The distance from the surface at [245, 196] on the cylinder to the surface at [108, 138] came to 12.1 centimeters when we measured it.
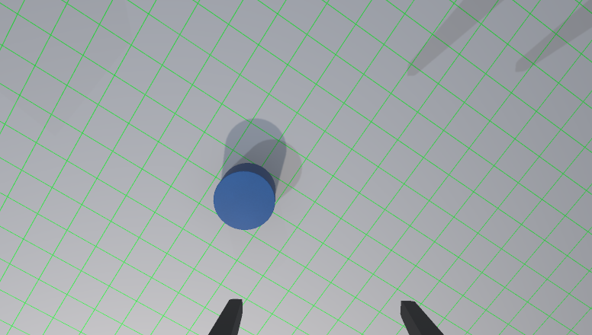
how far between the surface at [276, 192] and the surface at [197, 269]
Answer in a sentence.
Between the surface at [276, 192] and the surface at [197, 269], the distance is 9.7 centimeters.
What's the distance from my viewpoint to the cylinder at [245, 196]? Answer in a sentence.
Measured from the camera, the cylinder at [245, 196] is 25.6 centimeters away.
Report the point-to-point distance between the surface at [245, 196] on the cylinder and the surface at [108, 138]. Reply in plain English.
Straight-line distance, the surface at [245, 196] on the cylinder to the surface at [108, 138]: 12.1 centimeters.
